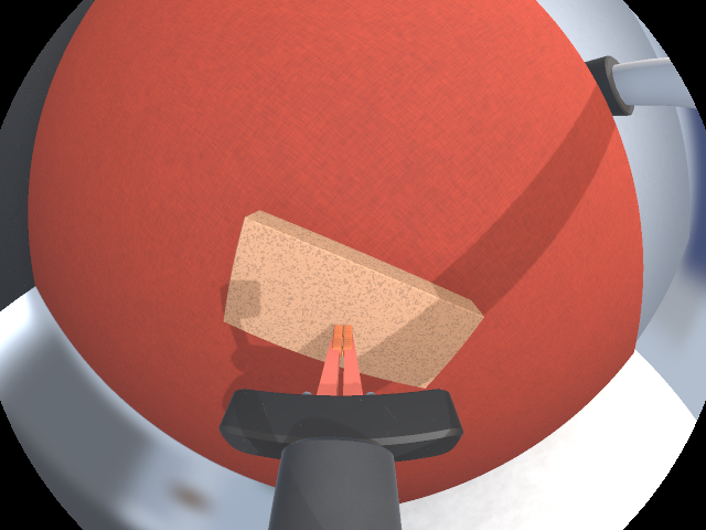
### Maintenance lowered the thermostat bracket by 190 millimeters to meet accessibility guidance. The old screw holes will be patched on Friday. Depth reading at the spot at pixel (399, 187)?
Approximately 183 millimeters

